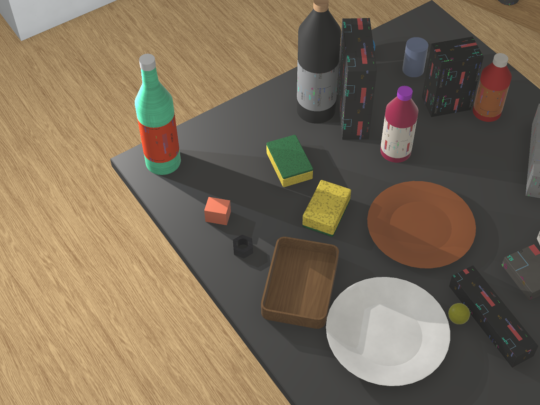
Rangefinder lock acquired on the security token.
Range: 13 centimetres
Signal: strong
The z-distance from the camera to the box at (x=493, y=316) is 166 centimetres.
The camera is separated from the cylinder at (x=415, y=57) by 205 centimetres.
